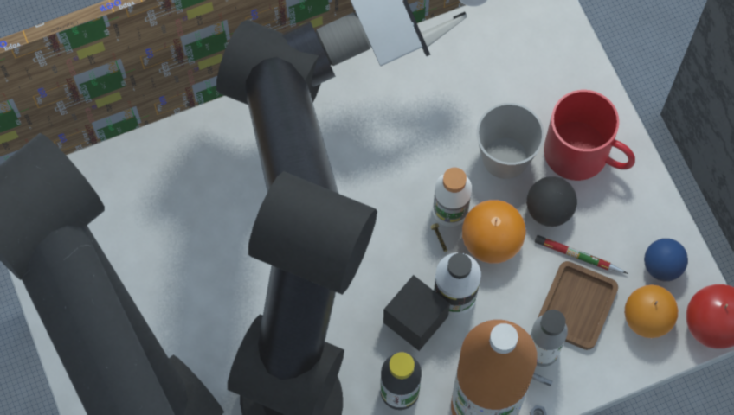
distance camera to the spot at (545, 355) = 2.03 m.
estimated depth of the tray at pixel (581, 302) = 2.1 m.
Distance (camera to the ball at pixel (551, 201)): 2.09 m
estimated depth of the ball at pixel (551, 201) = 2.09 m.
